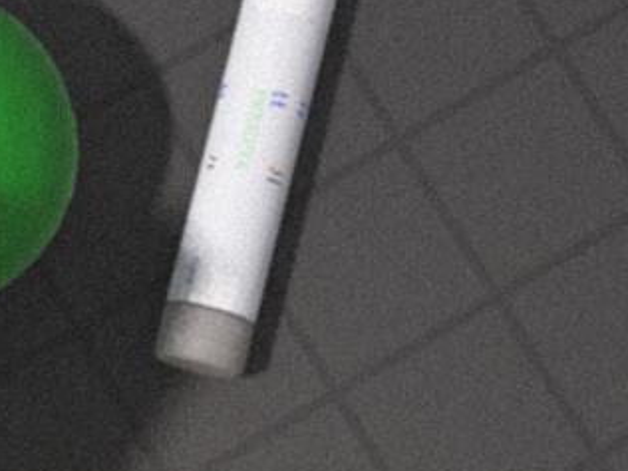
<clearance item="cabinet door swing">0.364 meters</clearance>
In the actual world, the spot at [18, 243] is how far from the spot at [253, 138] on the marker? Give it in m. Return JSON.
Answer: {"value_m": 0.059}
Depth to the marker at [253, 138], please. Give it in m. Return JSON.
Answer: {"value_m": 0.567}
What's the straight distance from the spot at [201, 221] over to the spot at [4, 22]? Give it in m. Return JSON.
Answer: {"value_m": 0.06}
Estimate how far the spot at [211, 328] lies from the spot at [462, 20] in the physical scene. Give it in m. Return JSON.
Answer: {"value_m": 0.09}
